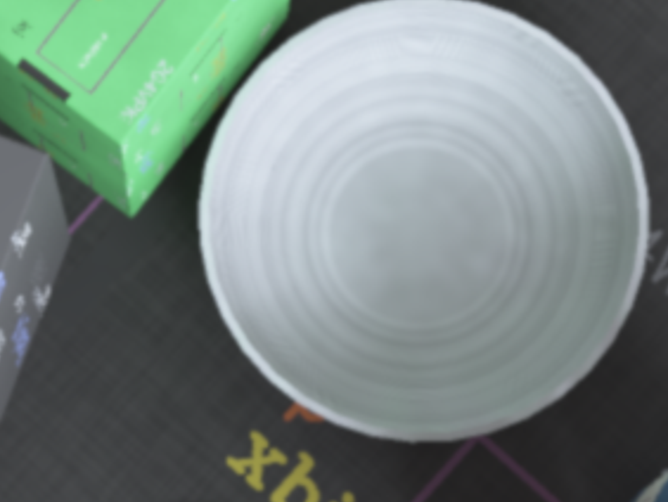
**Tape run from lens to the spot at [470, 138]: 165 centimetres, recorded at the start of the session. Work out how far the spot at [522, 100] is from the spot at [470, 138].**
3 centimetres

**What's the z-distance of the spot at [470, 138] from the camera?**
165 centimetres

